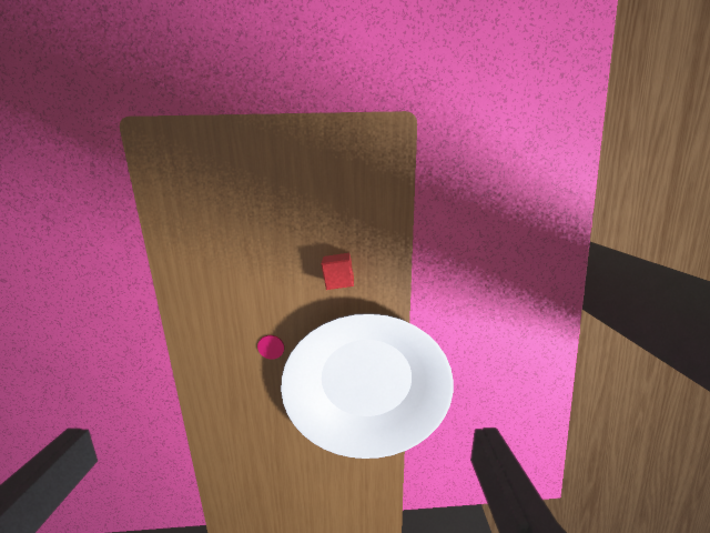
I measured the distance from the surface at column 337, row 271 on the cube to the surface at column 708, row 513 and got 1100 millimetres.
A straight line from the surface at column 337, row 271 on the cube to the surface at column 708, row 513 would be 1100 millimetres long.
